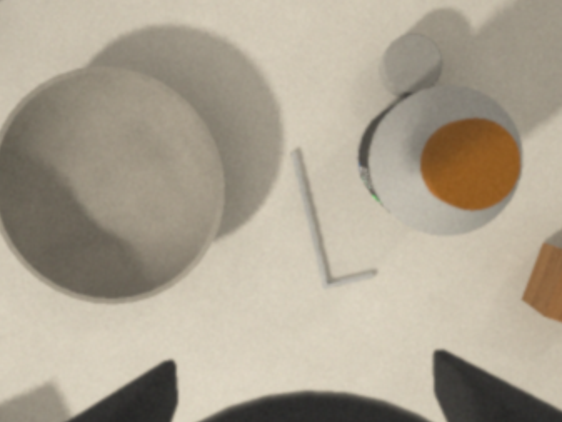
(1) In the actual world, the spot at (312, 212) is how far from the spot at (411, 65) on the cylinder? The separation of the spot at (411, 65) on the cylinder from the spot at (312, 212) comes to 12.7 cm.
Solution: 12.7 cm
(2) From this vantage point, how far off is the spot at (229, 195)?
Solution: 42.6 cm
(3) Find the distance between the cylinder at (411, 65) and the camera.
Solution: 37.8 cm
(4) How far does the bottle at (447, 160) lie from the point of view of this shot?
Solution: 24.7 cm
